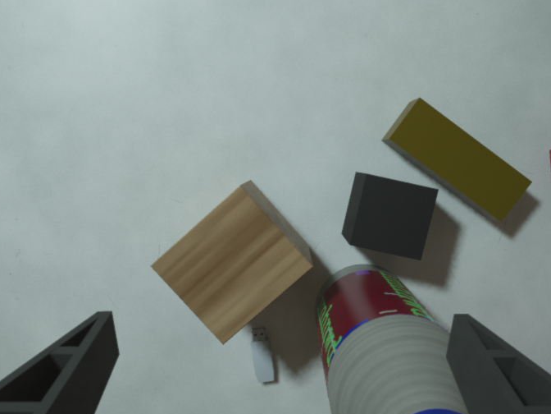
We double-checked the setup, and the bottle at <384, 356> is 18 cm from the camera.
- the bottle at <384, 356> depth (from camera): 18 cm.
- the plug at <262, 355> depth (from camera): 31 cm.
